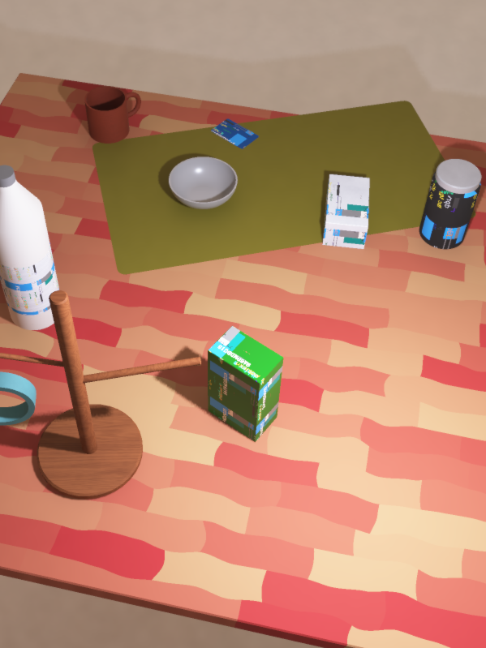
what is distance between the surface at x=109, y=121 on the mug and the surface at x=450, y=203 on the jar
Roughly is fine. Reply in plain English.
Looks like 68 cm.

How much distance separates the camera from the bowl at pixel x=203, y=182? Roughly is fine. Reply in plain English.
It's about 167 cm away.

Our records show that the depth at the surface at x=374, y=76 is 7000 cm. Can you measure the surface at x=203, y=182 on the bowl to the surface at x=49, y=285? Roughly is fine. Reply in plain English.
Roughly 42 cm in a straight line.

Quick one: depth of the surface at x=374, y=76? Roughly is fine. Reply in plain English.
I think there's been a mix-up: it looks like 338 cm, not 7000 cm.

